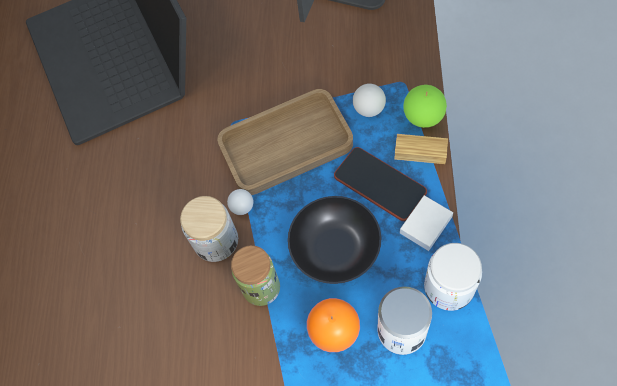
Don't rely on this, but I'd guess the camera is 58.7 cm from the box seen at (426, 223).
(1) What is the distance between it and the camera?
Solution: It's 113 cm away.
